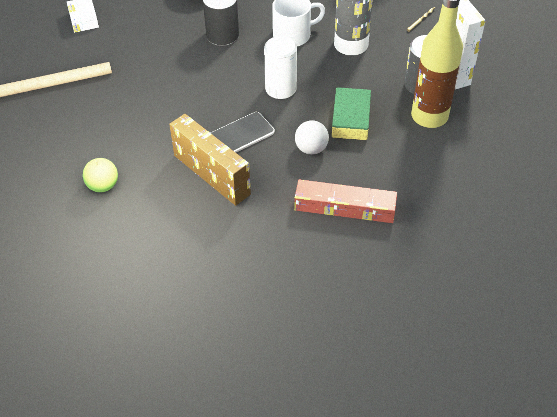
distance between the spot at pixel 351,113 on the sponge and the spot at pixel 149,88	0.44 metres
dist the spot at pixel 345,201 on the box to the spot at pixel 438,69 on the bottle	0.31 metres
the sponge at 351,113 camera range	1.72 metres
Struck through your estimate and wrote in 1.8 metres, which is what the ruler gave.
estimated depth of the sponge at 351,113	1.8 metres
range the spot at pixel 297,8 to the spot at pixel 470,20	0.43 metres
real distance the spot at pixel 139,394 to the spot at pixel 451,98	0.87 metres
